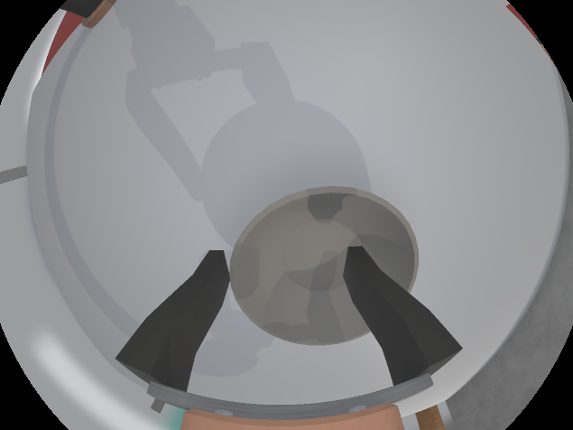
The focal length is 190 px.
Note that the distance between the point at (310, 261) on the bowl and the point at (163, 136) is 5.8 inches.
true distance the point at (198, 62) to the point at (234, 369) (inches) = 13.4
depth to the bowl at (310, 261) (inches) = 5.2
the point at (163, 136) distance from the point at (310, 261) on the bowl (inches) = 5.8
